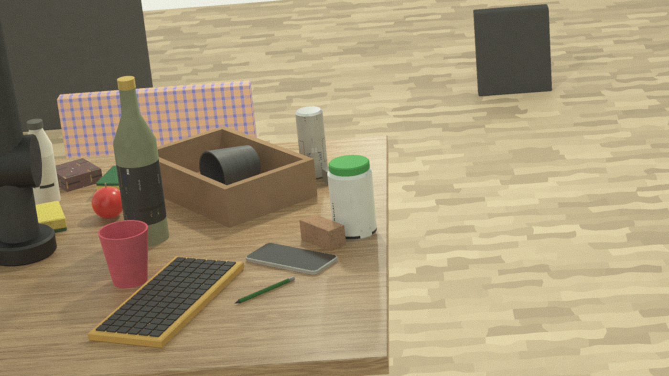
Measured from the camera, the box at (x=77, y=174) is 10.2 ft away.
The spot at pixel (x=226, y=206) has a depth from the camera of 9.4 ft.
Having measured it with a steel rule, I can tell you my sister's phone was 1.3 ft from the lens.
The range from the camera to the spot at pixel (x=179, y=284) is 8.6 ft.
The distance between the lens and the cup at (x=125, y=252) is 8.6 ft.
